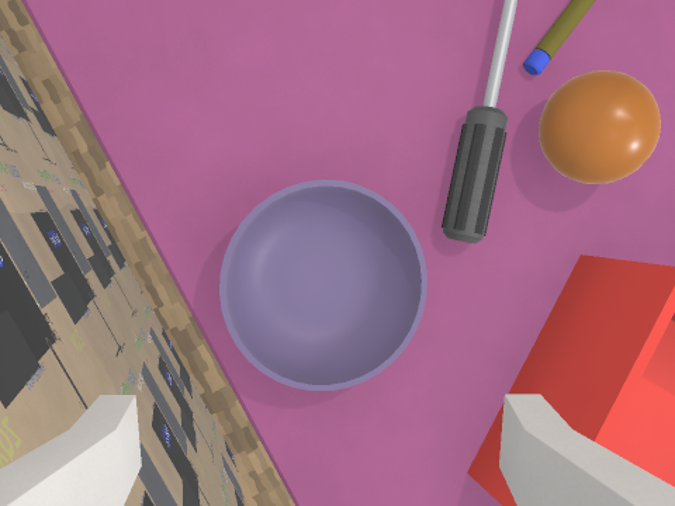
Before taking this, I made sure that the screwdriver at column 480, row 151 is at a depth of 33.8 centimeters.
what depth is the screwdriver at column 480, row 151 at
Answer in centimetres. 33.8 centimeters
